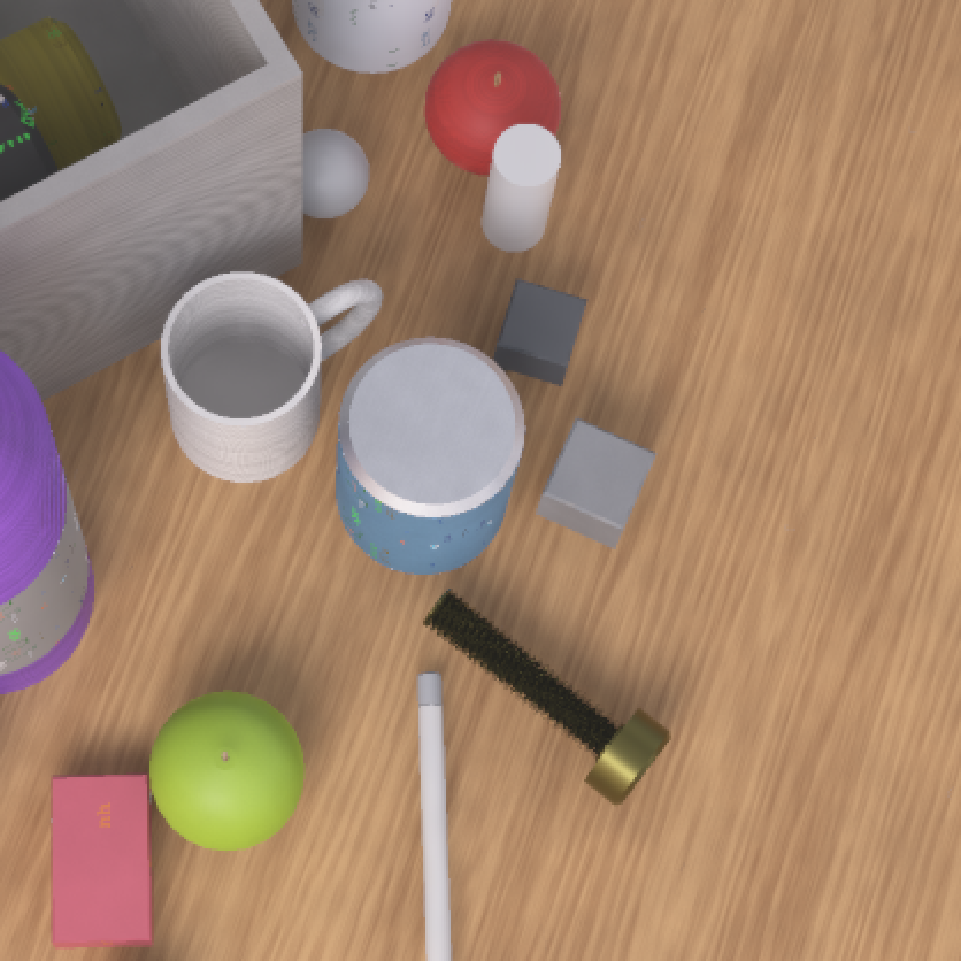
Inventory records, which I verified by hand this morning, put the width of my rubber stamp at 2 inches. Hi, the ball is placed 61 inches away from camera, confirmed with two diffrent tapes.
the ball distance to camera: 61 inches.
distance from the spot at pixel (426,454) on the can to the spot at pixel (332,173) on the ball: 8 inches.
